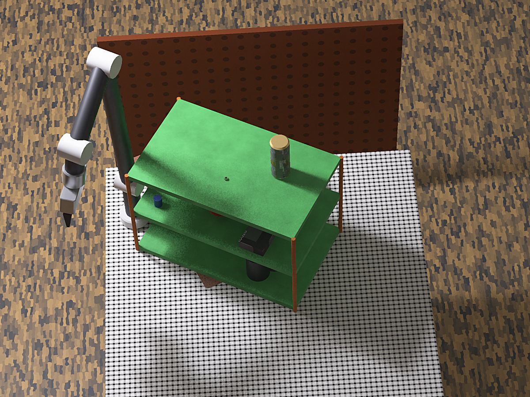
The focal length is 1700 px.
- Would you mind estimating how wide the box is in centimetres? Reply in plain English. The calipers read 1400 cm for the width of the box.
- 1400 cm can't be right. It looks like about 8 cm.
